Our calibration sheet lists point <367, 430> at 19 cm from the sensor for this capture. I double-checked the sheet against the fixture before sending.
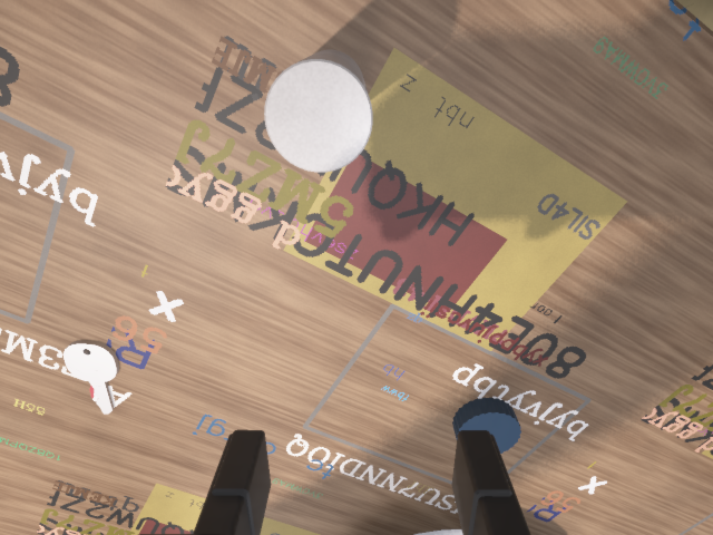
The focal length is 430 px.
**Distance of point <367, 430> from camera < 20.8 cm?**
yes

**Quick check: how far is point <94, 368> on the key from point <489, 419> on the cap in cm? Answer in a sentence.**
It comes to 16 cm.

